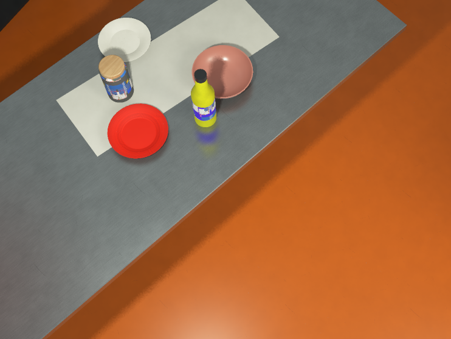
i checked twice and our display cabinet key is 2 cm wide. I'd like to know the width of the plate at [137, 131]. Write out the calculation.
Depth ~ 166.0 cm
Edge pixels: (107, 130), (168, 130)
Size in the image = 168 - 107 = 61 px
Focal length ~ 620 px
True size = depth * size in the image / focal length = 166.0 * 61 / 620 = 16.3 cm
